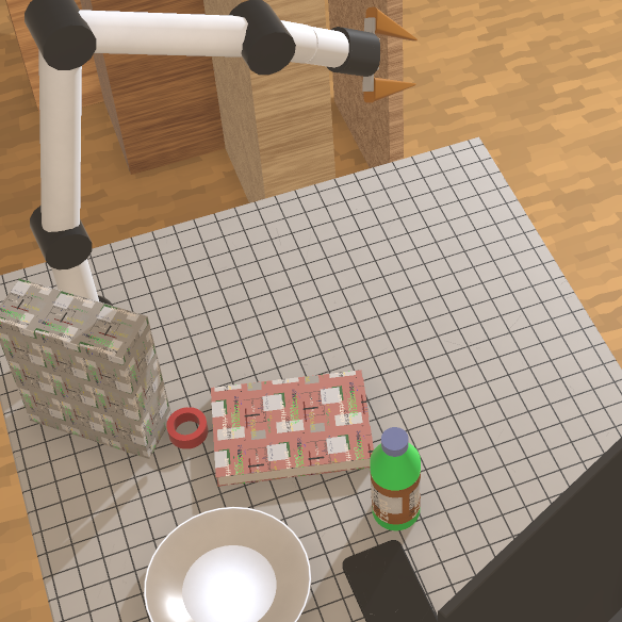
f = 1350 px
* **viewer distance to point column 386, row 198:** 1.92 meters
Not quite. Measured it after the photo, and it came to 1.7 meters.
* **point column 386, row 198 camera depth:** 1.7 meters
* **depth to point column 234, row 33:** 1.29 meters
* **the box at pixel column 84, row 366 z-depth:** 1.38 meters
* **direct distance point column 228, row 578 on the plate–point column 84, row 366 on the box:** 0.26 meters
